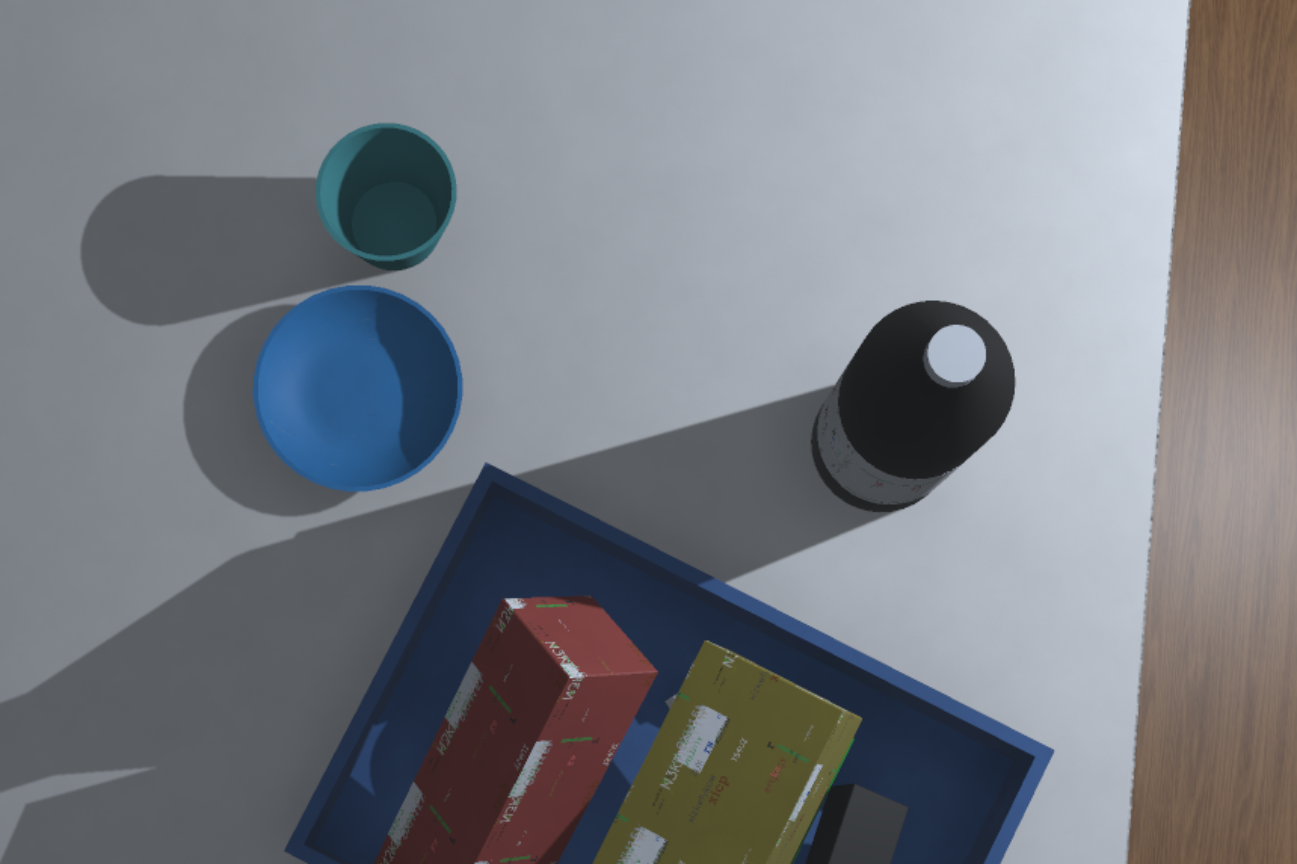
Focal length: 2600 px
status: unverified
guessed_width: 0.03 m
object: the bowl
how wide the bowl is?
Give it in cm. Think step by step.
Depth ≈ 162.3 cm
Edge pixels: (254, 388), (461, 388)
Apparent size = 461 - 254 = 207 px
Real size = depth · apparent size / focal length = 162.3 · 207 / 2600 = 12.9 cm
